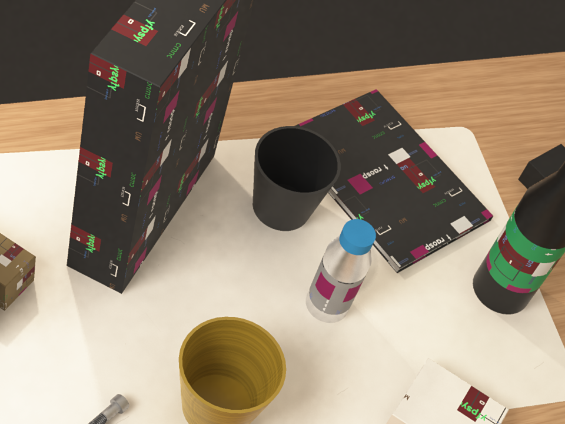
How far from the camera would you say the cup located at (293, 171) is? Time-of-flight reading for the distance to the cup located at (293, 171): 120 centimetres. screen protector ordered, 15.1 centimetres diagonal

120 centimetres

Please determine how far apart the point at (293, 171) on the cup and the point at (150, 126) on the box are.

roughly 31.6 centimetres

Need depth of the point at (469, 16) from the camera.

roughly 259.4 centimetres

